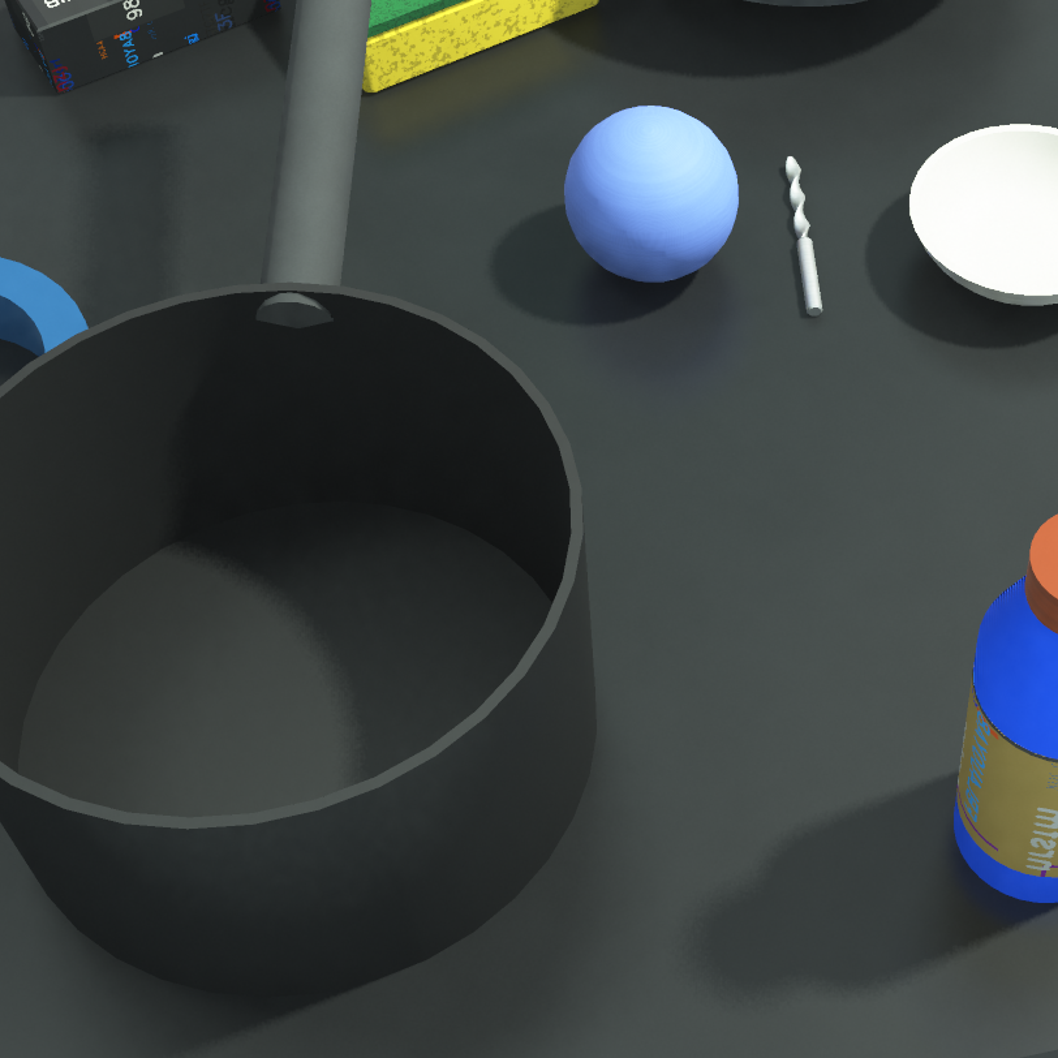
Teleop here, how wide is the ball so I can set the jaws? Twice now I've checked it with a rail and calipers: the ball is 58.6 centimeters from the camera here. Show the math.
Depth: about 58.6 cm (from the question)
Endpoints: (589, 132), (713, 256)
Size in the image = sqrt((713 - 589)^2 + (256 - 132)^2) = 175 px
Focal length: about 2210 px
Physical size = depth * size in the image / focal length = 58.6 * 175 / 2210 = 4.6 cm
